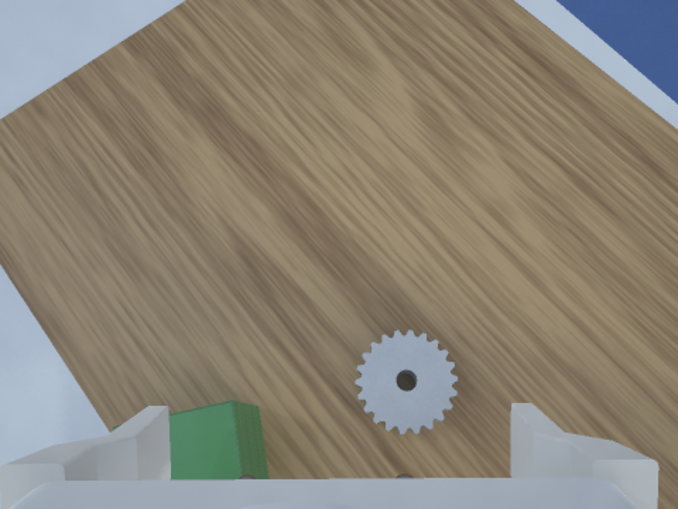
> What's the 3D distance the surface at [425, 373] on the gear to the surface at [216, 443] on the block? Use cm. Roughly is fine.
9 cm
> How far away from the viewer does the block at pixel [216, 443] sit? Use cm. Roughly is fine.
19 cm
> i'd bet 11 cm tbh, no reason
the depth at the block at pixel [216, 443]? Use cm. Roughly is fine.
19 cm
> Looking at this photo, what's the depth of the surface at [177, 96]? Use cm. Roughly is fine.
29 cm
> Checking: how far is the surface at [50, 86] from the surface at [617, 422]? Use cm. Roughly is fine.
34 cm
